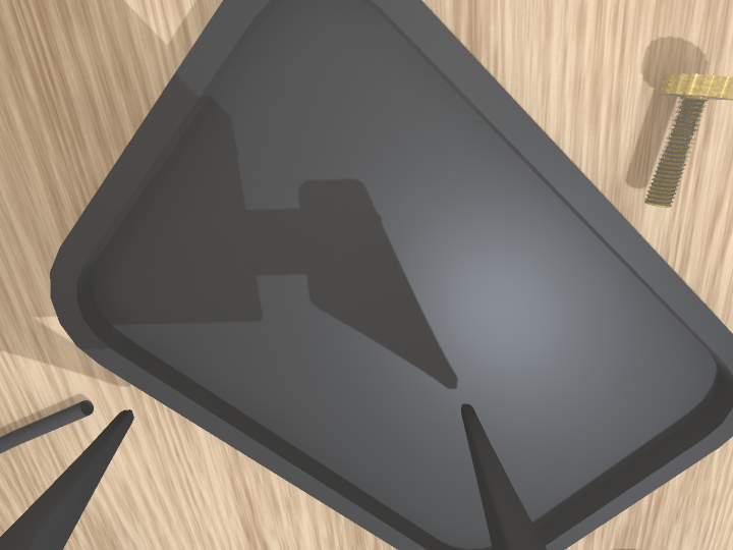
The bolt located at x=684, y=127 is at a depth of 4 inches.
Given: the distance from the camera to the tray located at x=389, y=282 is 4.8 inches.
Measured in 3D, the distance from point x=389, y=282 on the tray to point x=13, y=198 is 3.9 inches.
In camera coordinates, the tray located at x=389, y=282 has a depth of 4.8 inches.
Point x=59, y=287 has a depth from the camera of 4.5 inches.
